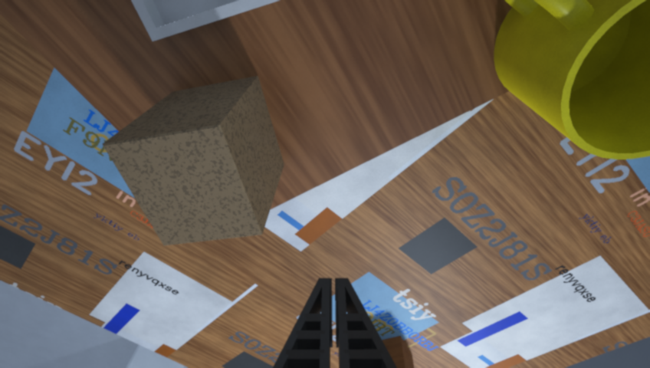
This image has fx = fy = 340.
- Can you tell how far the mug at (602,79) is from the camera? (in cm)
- around 19 centimetres
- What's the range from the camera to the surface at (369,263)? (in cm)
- around 30 centimetres
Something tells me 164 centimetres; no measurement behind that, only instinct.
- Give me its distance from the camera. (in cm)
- around 30 centimetres
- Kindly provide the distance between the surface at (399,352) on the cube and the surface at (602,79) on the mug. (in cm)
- around 29 centimetres
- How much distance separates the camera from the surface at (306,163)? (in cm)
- around 25 centimetres
